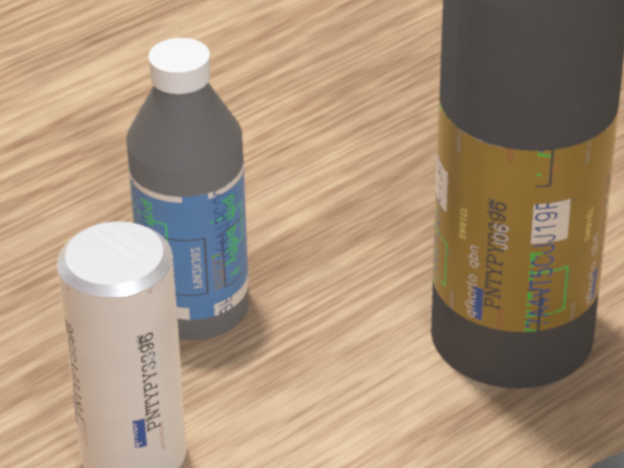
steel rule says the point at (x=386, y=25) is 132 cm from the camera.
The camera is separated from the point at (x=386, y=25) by 132 cm.
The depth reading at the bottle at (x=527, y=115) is 93 cm.
